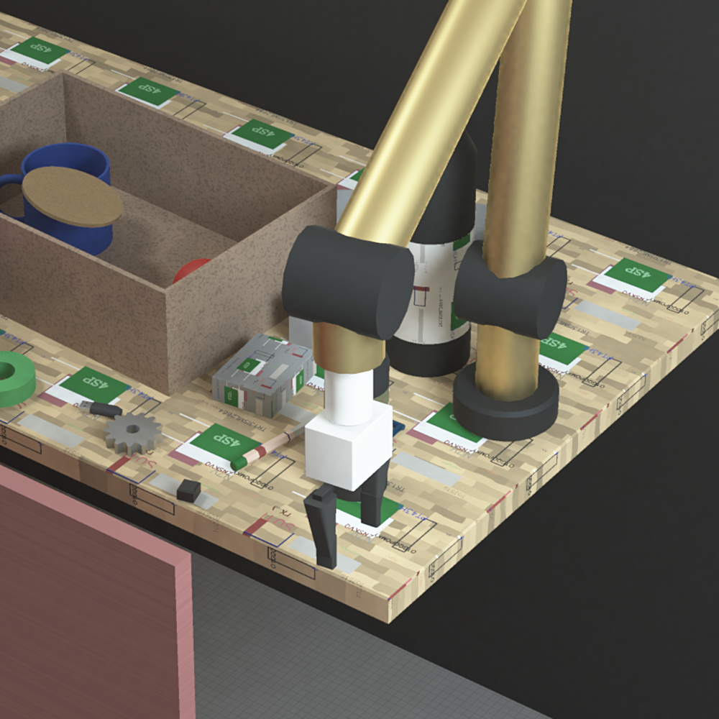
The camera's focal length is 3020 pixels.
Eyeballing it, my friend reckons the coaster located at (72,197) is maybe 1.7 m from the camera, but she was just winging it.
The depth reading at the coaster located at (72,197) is 3.06 m.
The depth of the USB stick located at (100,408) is 2.92 m.
